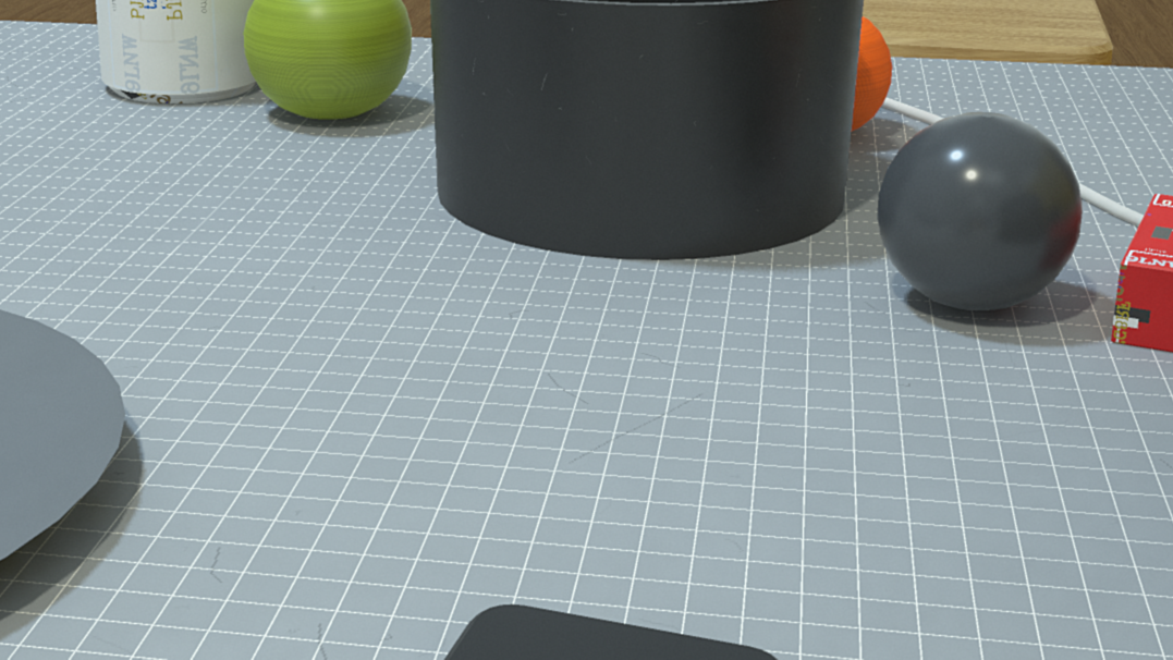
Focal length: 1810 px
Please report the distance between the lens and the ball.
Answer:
22.8 inches
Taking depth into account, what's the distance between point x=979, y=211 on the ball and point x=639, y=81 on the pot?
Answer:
5.1 inches
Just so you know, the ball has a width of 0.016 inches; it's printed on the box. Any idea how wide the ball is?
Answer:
It looks closer to 2.6 inches, so I'd double-check that 0.016 inches.
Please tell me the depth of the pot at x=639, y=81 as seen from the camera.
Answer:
25.2 inches
